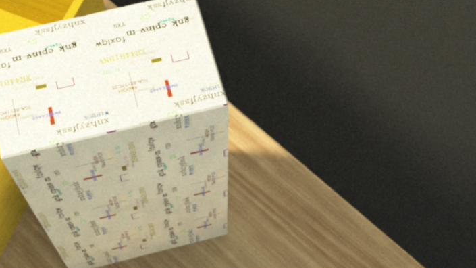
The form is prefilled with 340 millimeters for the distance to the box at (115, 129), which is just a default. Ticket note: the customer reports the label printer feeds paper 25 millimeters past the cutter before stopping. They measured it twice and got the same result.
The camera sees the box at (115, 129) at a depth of 333 millimeters.
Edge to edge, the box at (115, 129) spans 96 millimeters.
